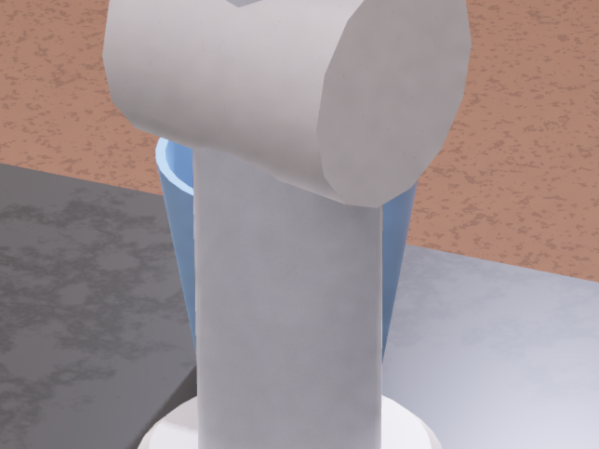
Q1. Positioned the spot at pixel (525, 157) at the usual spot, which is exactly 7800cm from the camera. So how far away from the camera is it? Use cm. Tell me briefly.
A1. Roughly 322.5cm. The 7800cm figure must have the wrong number or unit.

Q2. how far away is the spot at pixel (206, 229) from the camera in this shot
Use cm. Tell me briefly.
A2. Depth: 100.2cm.

